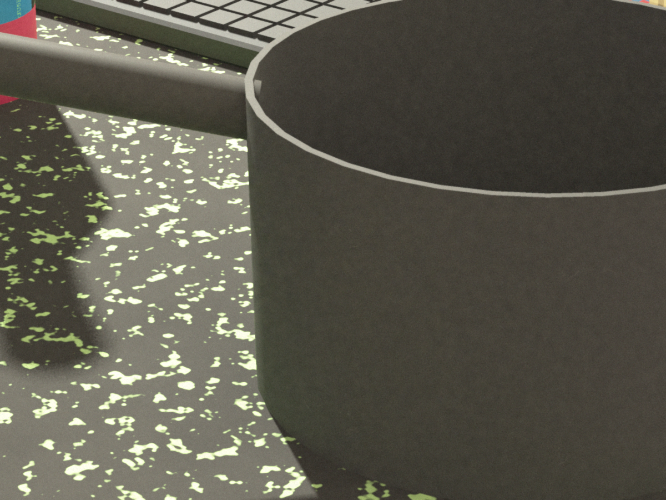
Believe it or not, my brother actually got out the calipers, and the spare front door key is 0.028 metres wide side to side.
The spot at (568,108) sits 0.907 metres from the camera.
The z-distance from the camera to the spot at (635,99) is 0.894 metres.
